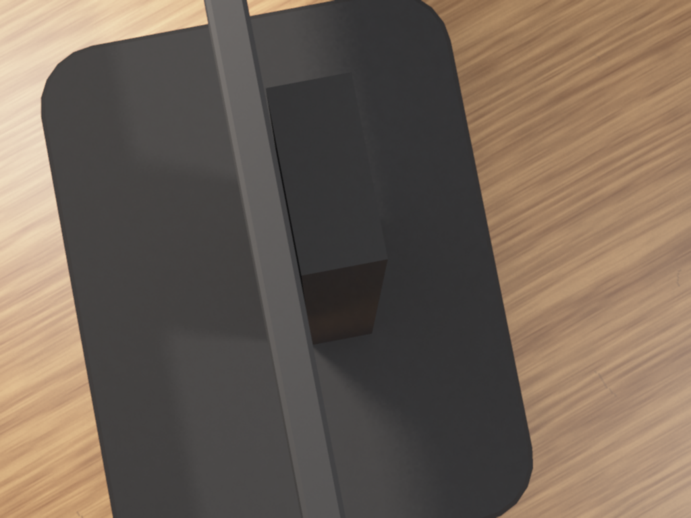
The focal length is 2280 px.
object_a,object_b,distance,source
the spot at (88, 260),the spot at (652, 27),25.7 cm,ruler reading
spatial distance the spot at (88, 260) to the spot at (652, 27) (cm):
25.7
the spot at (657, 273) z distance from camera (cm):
95.3
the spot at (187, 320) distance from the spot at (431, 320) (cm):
10.1
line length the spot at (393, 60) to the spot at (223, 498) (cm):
19.5
